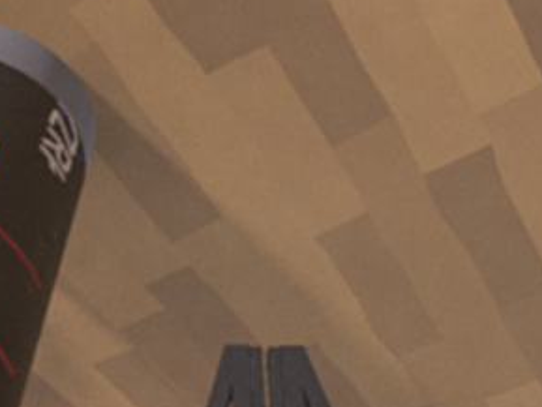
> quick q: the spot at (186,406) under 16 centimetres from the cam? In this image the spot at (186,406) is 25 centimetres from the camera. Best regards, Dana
no
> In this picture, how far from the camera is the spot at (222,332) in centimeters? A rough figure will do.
23 centimetres
